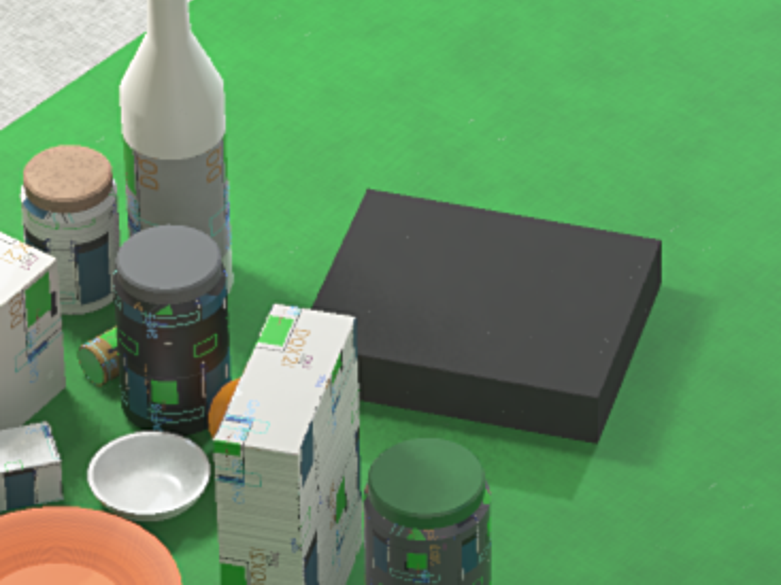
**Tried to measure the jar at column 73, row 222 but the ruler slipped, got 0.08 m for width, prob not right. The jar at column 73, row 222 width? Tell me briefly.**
About 0.07 m.

